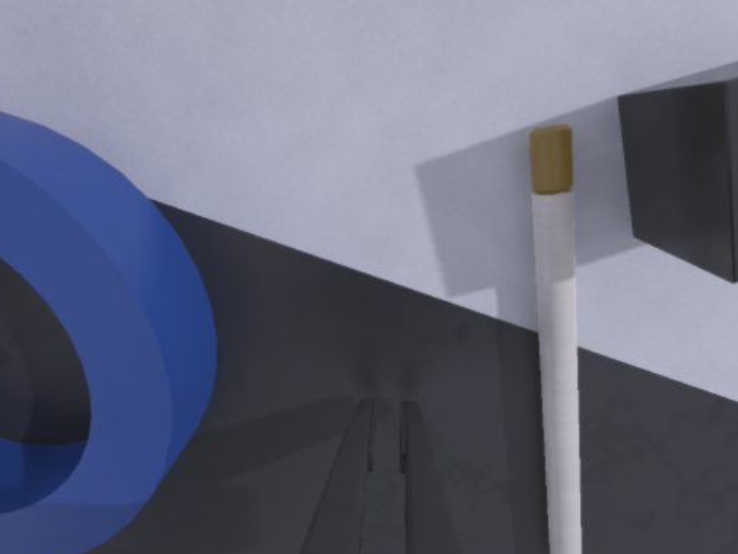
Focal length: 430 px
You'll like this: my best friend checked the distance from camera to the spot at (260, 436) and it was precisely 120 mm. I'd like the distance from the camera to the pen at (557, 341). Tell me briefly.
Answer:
96 mm from the camera.
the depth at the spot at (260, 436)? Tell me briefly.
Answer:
According to the information above, 120 mm.
